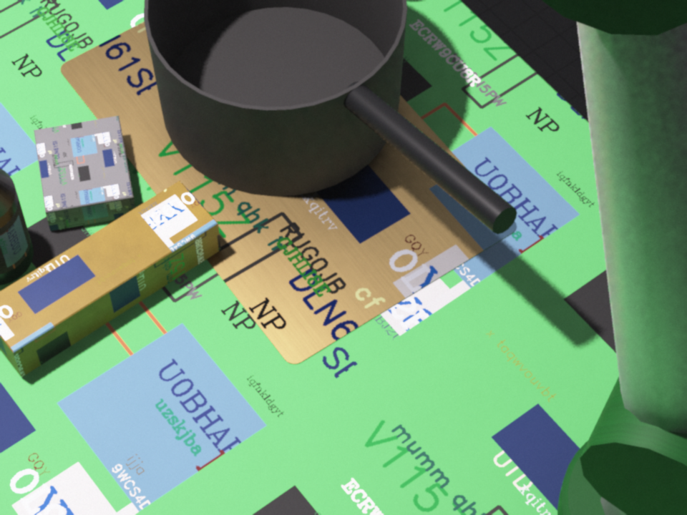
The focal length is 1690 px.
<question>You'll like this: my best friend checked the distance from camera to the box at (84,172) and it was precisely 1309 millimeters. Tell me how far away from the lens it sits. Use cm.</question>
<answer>130.9 cm.</answer>
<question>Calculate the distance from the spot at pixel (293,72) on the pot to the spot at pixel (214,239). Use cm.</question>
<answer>18.4 cm.</answer>
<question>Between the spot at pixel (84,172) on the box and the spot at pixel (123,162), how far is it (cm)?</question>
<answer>3.1 cm.</answer>
